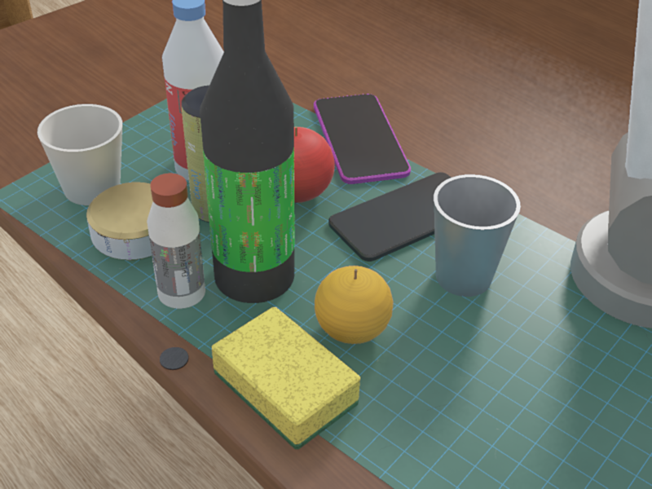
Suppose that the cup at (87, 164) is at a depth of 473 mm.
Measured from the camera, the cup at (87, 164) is 473 mm away.
